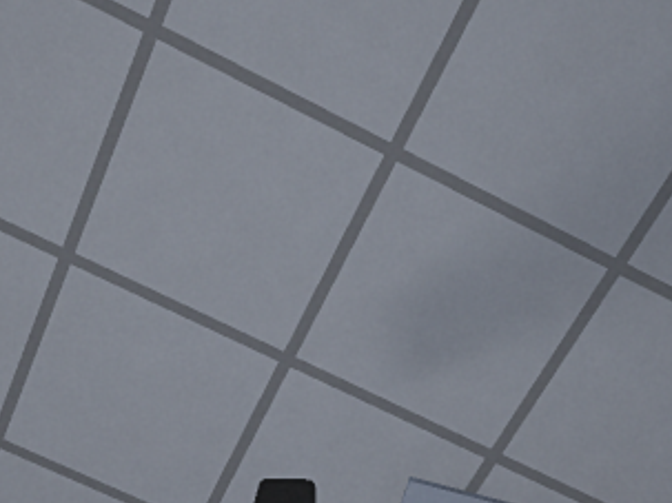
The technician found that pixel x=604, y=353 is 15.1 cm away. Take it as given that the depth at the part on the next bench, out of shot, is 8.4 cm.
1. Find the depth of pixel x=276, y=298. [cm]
The camera is 15.5 cm from pixel x=276, y=298.
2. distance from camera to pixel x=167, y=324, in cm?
The depth is 16 cm.
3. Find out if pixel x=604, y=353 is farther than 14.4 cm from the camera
yes
